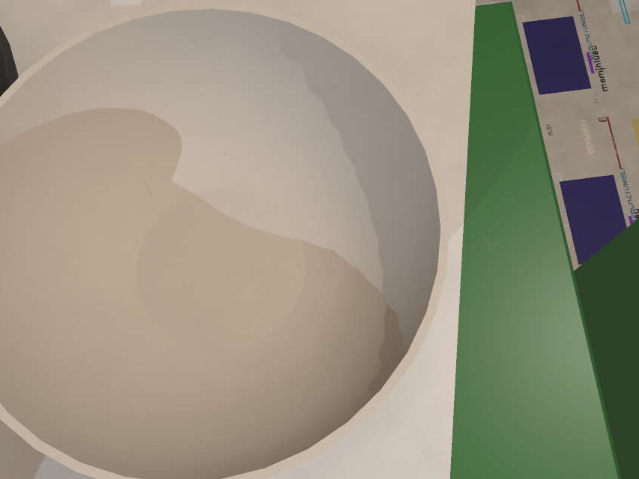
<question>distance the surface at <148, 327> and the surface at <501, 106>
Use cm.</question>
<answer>18 centimetres</answer>
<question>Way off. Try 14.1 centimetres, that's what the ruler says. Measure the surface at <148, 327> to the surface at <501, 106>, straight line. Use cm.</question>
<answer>14.1 centimetres</answer>
